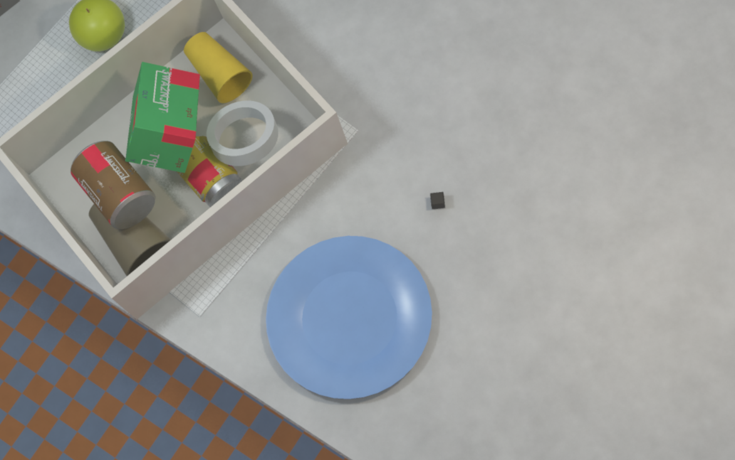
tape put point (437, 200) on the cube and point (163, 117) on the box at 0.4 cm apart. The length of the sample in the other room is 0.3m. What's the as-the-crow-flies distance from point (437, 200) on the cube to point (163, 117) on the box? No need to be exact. 0.4 cm can't be right. It looks like about 0.4m.
